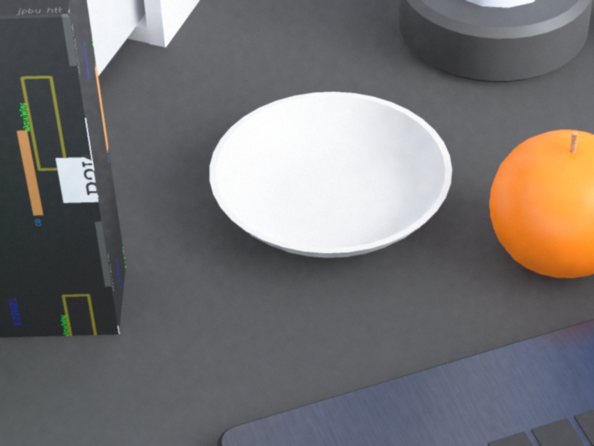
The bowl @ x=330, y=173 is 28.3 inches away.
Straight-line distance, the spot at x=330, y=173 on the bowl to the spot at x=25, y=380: 7.1 inches.
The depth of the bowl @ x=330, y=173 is 28.3 inches.
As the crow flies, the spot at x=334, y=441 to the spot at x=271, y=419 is 1.1 inches.
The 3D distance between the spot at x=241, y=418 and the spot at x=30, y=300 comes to 4.1 inches.
